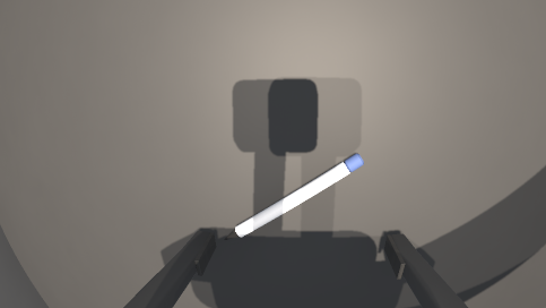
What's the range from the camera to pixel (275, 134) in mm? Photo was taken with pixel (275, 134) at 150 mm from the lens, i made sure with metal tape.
The scene depth at pixel (275, 134) is 150 mm.

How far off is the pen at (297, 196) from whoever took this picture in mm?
The pen at (297, 196) has a depth from the camera of 149 mm.

